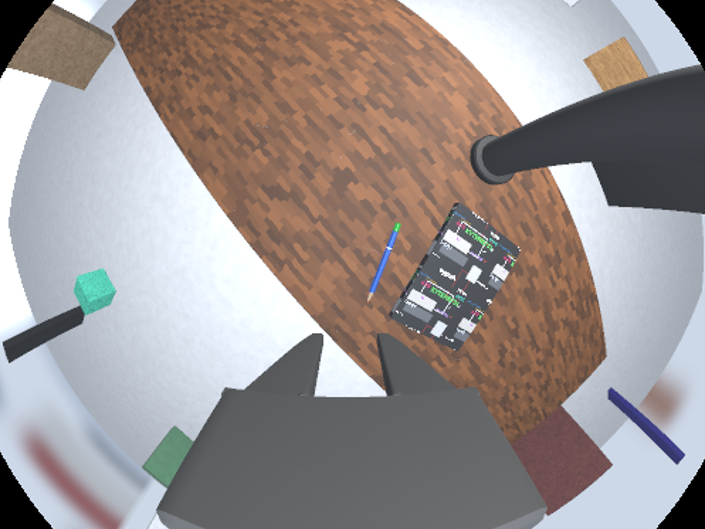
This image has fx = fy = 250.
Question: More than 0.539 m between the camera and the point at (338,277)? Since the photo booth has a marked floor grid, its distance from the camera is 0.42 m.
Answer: no

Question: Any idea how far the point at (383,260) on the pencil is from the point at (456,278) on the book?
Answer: 0.127 m

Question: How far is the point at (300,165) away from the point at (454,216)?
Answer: 0.267 m

